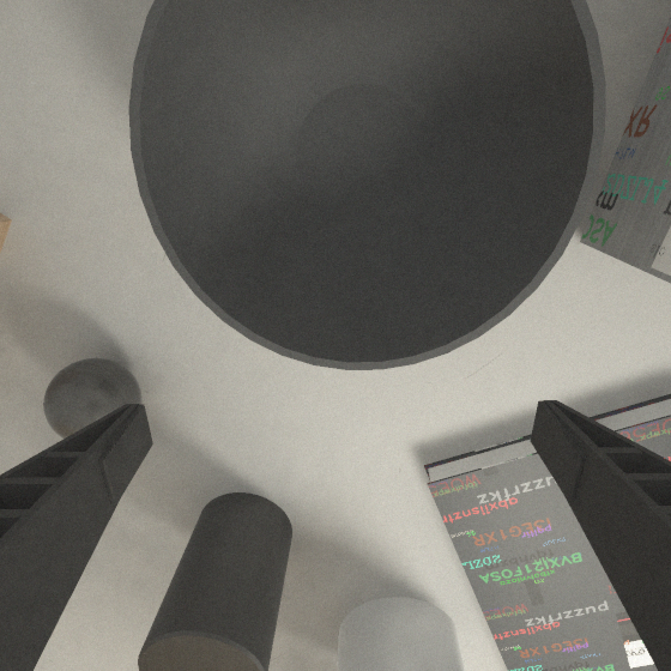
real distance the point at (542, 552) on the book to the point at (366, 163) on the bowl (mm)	215
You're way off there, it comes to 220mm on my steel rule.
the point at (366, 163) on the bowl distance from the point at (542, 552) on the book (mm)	220
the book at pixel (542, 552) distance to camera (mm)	240
